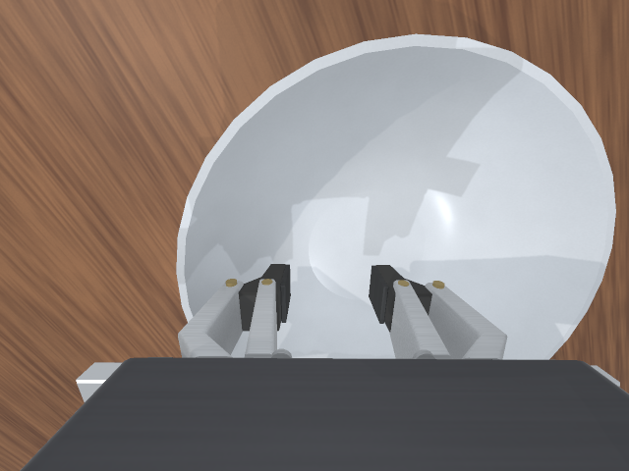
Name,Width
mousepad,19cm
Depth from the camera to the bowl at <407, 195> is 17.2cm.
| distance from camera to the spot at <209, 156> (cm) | 10 |
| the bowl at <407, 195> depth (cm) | 17.2 |
